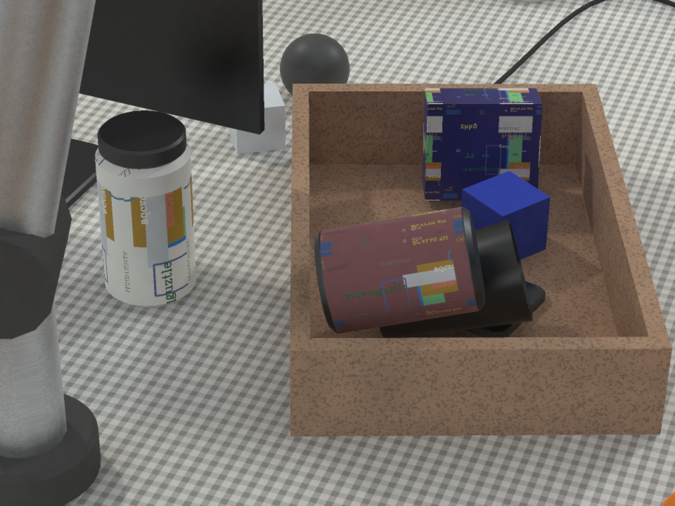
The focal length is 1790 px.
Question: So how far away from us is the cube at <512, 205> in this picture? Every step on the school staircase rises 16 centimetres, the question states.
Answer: 140.9 centimetres

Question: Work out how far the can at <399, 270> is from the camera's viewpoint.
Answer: 122.5 centimetres

